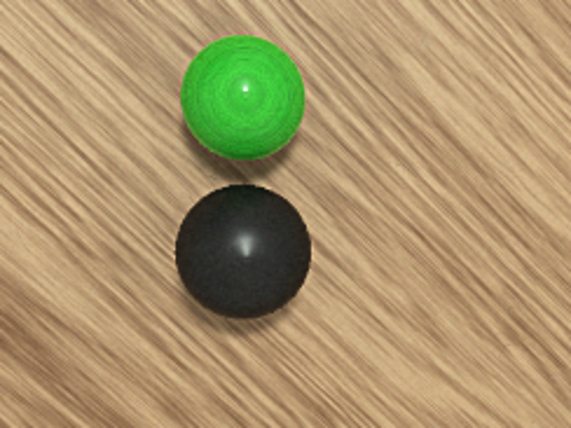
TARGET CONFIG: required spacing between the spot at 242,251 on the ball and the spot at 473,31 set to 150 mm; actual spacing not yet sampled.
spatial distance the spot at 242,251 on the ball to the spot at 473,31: 199 mm.
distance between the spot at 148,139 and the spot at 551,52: 243 mm.
